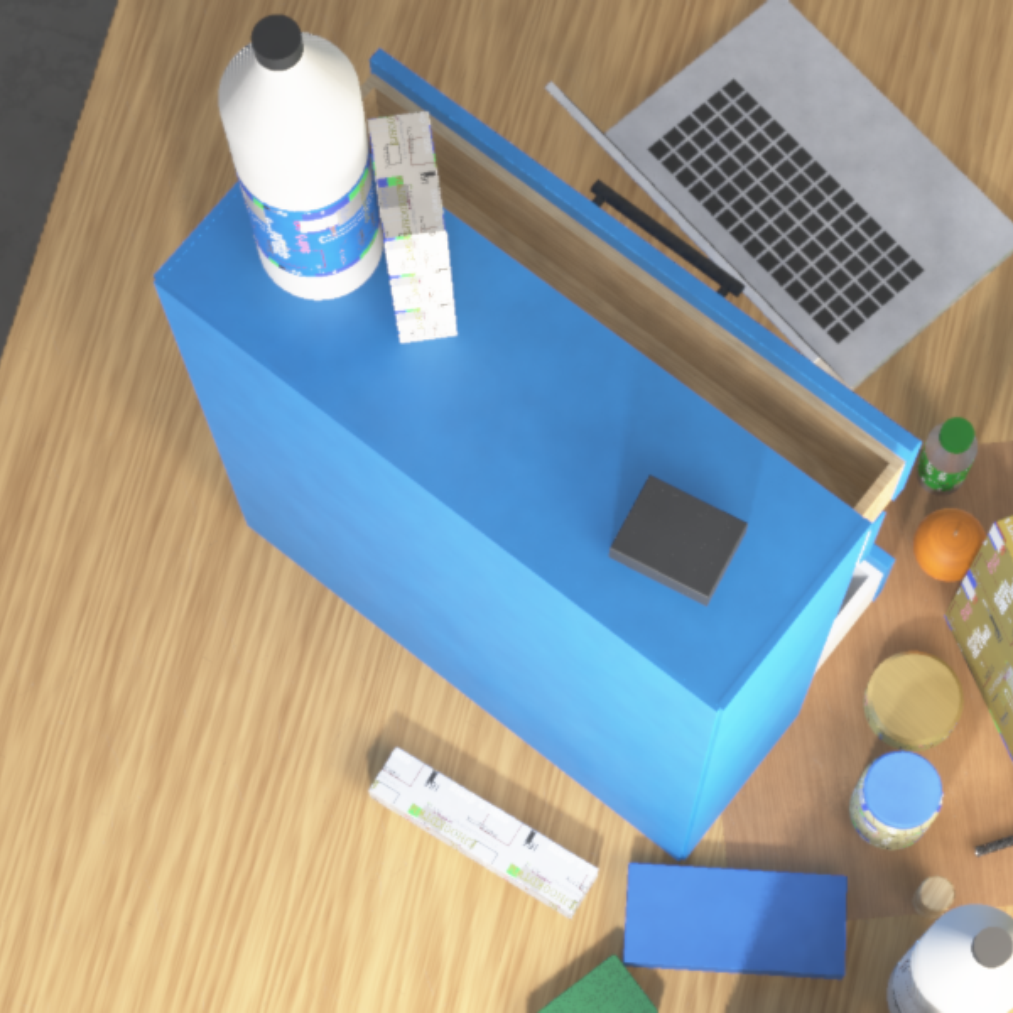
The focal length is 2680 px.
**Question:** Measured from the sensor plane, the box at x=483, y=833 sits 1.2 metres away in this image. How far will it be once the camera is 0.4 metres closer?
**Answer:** 0.8 metres

